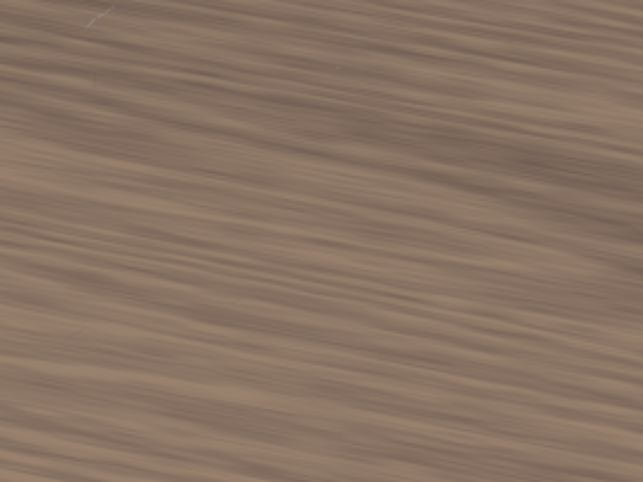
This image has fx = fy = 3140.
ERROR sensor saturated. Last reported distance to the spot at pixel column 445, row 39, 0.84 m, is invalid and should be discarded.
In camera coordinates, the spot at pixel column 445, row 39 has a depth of 1.7 m.
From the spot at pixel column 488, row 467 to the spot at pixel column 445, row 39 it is 0.27 m.
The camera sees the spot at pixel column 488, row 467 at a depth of 1.54 m.
